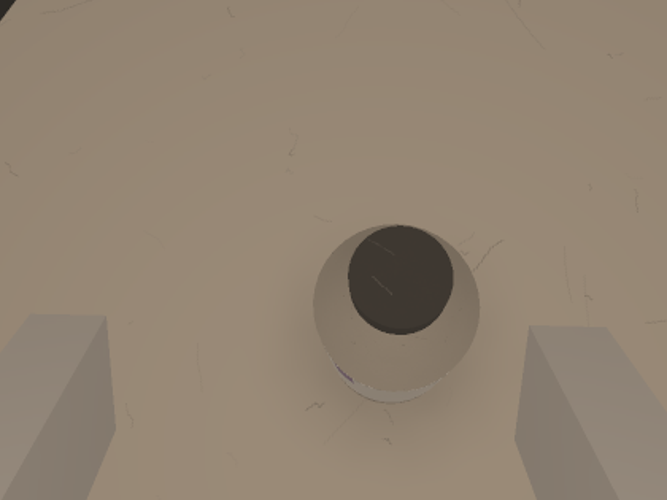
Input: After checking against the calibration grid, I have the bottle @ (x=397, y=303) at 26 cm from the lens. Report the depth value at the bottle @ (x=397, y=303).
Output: 26 cm
